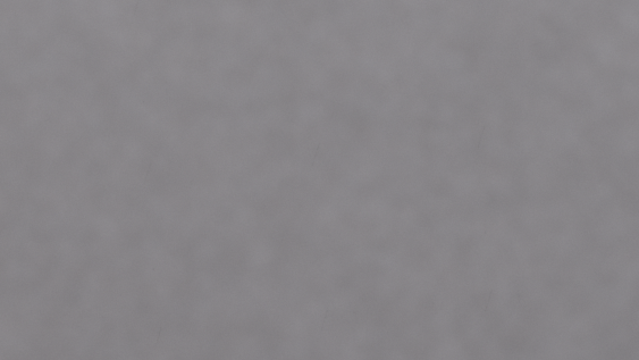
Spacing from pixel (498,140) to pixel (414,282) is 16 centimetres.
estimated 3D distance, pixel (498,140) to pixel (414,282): 16 centimetres
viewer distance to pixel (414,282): 500 centimetres
